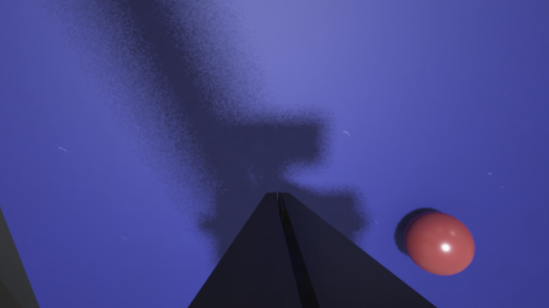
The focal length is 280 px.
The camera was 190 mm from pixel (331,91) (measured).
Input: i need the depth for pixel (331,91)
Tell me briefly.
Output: It's 190 mm away.
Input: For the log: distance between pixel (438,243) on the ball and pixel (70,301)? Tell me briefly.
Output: I get 290 mm.
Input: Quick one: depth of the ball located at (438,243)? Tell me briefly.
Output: It's 186 mm away.
